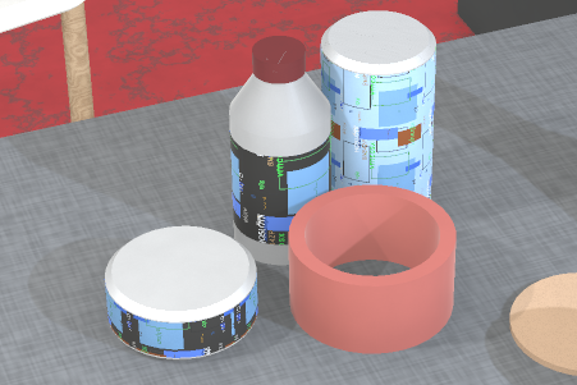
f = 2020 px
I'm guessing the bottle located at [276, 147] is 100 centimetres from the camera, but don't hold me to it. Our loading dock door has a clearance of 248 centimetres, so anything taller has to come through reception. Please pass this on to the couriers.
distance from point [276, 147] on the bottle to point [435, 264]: 11.2 centimetres.
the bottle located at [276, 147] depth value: 113.7 centimetres.
